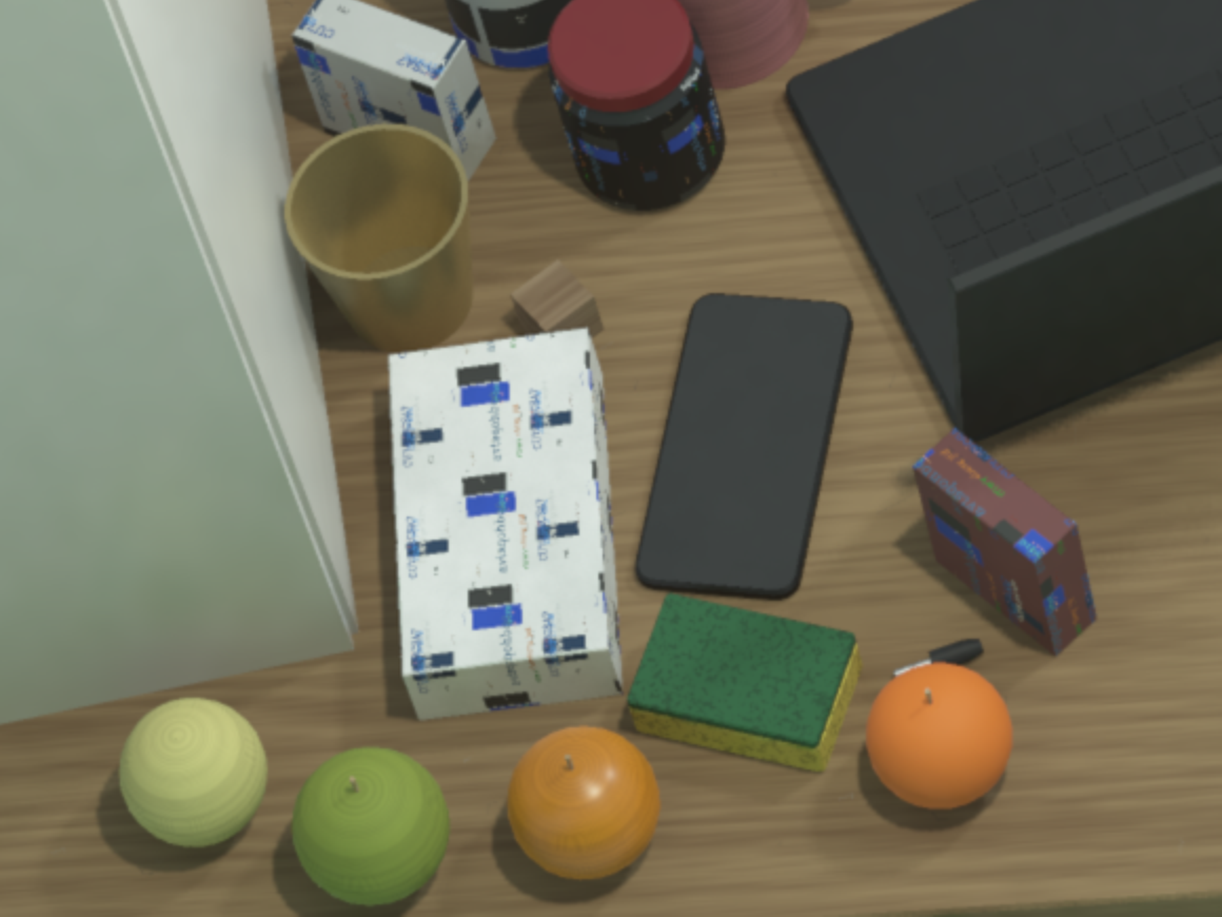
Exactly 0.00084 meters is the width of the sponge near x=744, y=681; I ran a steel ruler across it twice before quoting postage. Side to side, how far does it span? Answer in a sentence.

About 0.06 meters, going by the photo. Is 0.00084 meters a typo?

